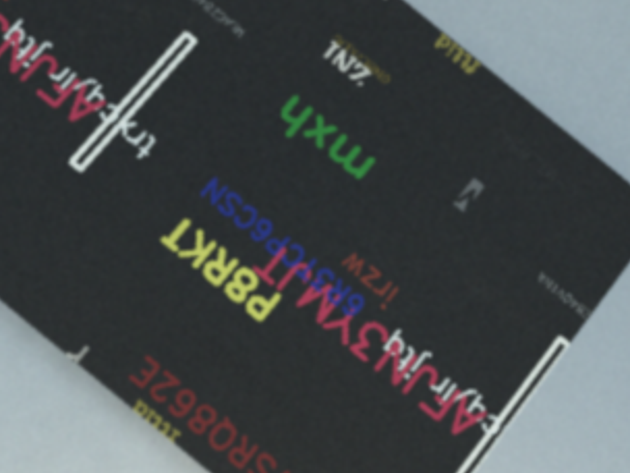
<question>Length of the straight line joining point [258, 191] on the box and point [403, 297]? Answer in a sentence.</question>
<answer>Point [258, 191] on the box and point [403, 297] are 63 mm apart.</answer>
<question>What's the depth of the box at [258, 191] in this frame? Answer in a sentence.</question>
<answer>Seen from the camera, the box at [258, 191] lies at a depth of 321 mm.</answer>
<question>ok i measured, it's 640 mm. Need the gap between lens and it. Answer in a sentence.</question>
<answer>The range from the camera to the box at [258, 191] is 640 mm.</answer>
